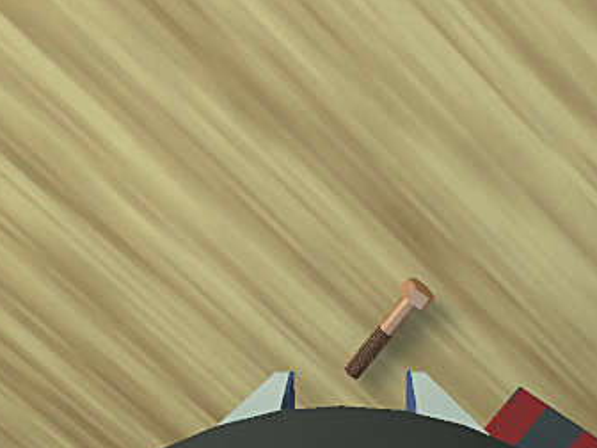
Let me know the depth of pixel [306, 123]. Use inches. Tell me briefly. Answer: I'd say 7.1 in.
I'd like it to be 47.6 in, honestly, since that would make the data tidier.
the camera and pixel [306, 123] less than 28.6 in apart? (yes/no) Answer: yes
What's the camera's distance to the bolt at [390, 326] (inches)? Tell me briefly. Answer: I'd estimate 7.3 in.
